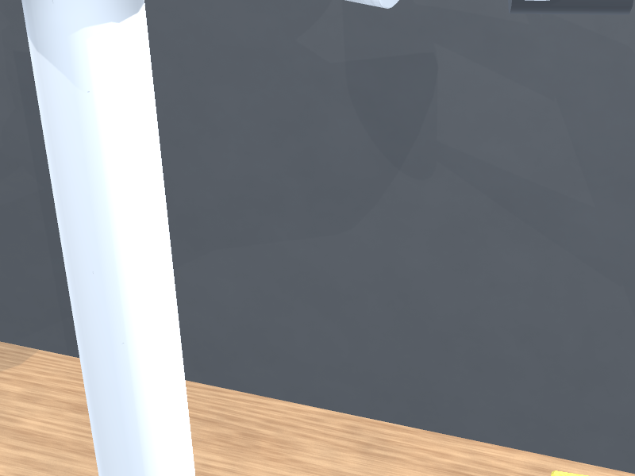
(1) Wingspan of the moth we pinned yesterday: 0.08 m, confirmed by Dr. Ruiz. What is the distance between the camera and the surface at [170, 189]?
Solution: Roughly 1.439 m
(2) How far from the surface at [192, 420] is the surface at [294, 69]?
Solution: Roughly 0.343 m
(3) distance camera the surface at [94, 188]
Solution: Roughly 0.686 m
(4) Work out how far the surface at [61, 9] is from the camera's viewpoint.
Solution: Roughly 0.632 m
